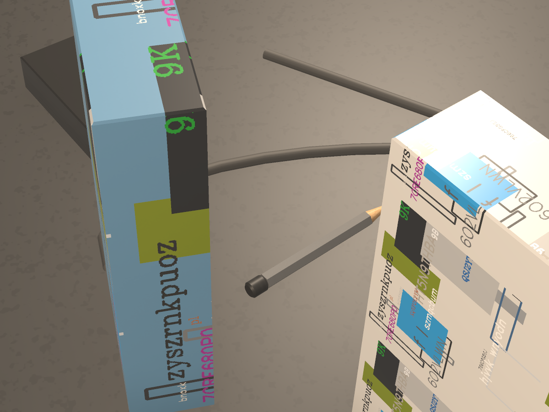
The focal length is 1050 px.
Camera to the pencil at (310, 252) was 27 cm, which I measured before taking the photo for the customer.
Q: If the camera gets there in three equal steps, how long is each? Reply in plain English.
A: That would be 9 cm.
